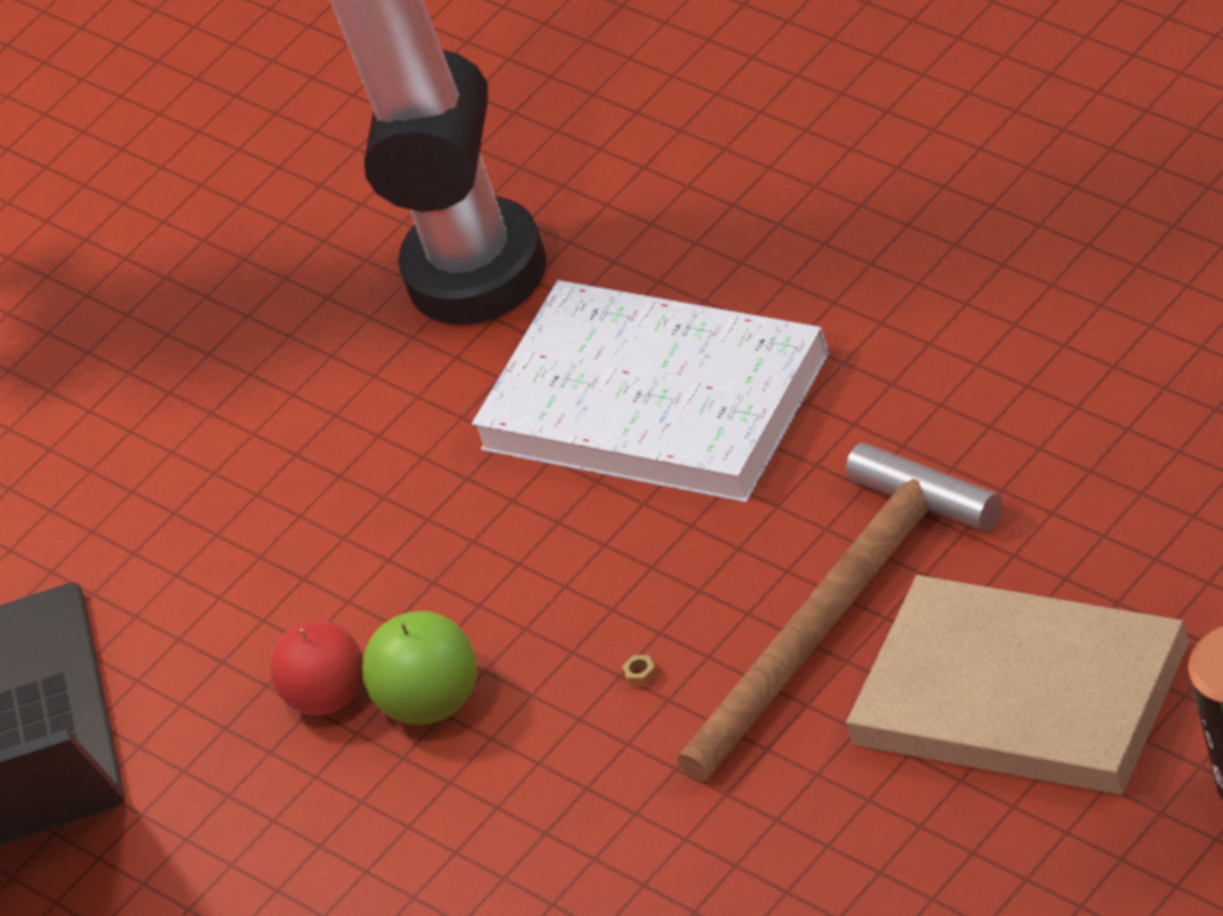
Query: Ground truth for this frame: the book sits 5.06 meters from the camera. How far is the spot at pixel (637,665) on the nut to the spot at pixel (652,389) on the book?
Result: I get 0.31 meters.
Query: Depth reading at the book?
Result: The depth is 5.06 meters.
